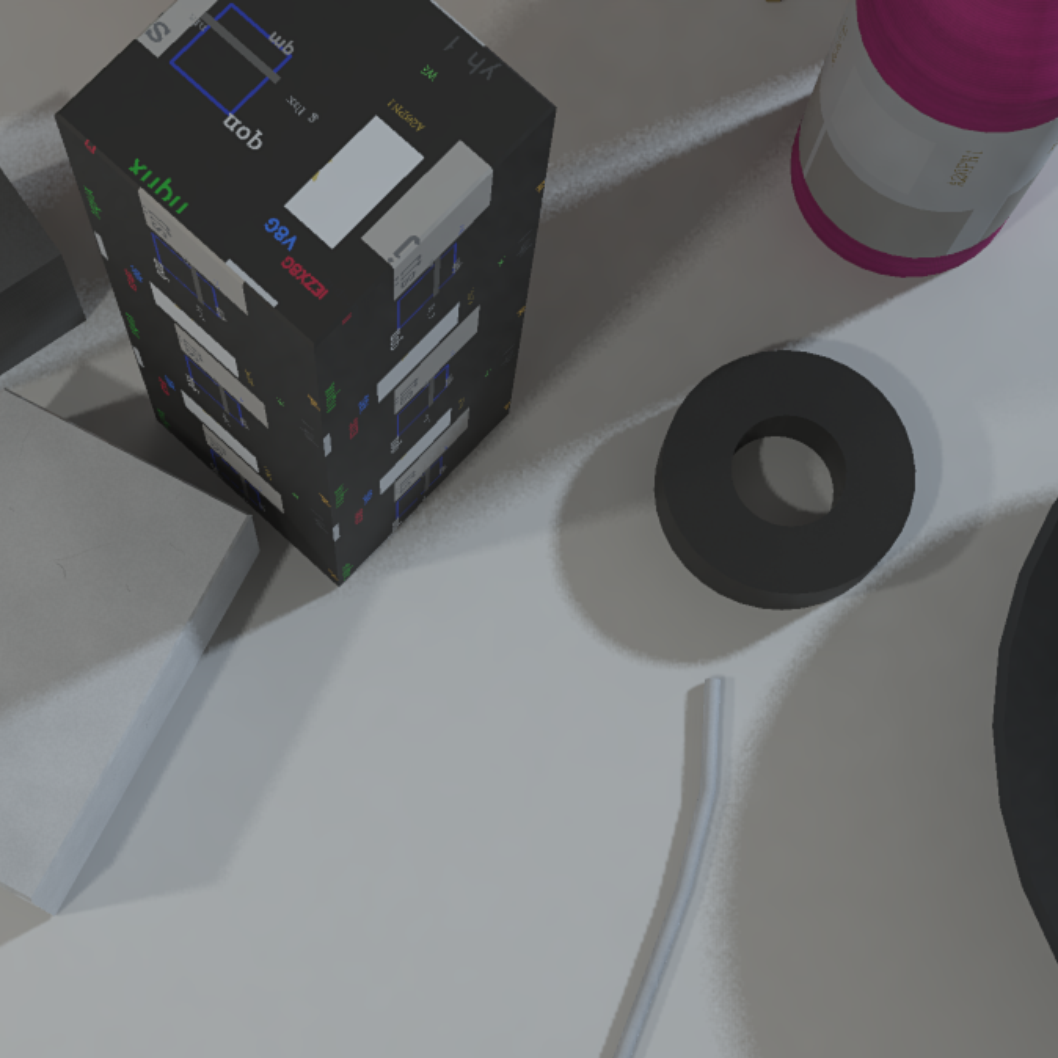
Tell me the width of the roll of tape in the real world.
Approx. 7.3 cm
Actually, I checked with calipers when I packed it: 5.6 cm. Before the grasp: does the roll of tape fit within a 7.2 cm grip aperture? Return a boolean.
True
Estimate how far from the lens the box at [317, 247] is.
Approx. 33.3 cm
